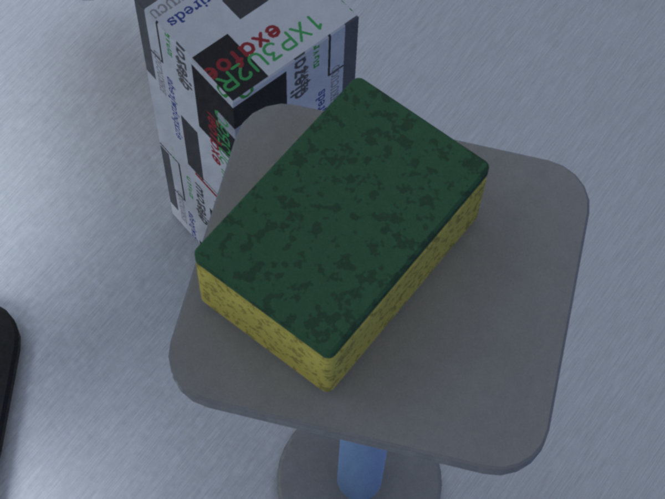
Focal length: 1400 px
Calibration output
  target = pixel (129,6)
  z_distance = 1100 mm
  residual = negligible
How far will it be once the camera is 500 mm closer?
600 mm
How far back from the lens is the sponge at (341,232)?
593 mm
